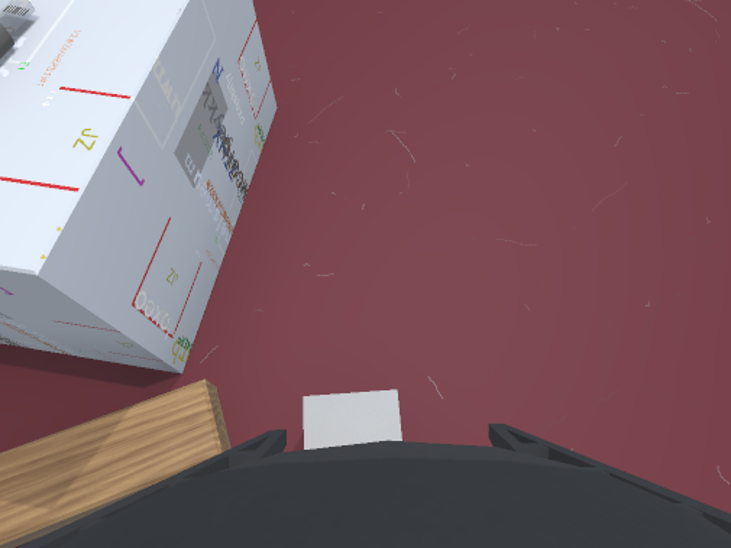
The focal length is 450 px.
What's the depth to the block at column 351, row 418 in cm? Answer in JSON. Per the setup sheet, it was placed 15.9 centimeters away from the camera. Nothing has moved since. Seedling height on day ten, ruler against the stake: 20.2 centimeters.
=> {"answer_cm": 15.9}
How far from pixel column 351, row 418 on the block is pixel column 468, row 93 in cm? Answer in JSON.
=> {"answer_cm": 21.4}
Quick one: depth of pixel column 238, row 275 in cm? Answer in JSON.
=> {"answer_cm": 22.3}
